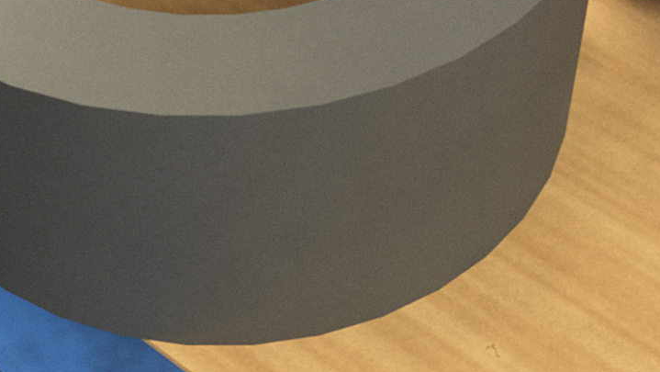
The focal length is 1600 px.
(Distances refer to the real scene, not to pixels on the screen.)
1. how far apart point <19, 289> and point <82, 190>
Roughly 3.2 centimeters.
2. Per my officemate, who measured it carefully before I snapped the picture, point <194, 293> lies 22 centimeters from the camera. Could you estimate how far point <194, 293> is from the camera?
22 centimeters.
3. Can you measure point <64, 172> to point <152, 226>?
Roughly 1.4 centimeters.
